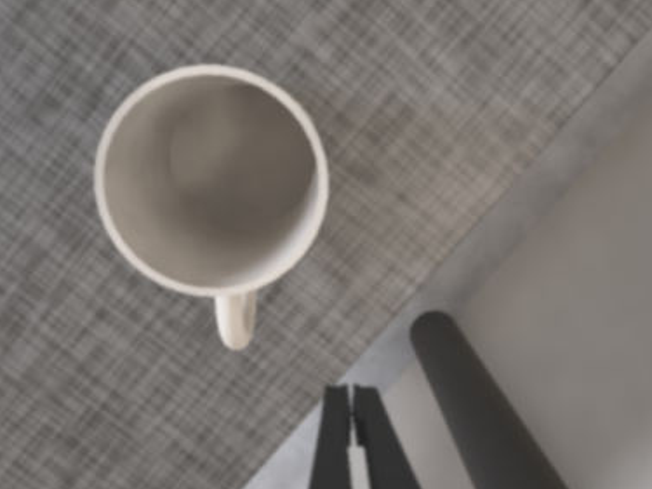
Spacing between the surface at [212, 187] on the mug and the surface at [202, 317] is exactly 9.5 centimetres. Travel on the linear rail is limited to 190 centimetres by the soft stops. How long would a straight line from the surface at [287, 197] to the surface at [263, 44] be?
10.4 centimetres
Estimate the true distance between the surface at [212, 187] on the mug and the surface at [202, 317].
9.5 centimetres
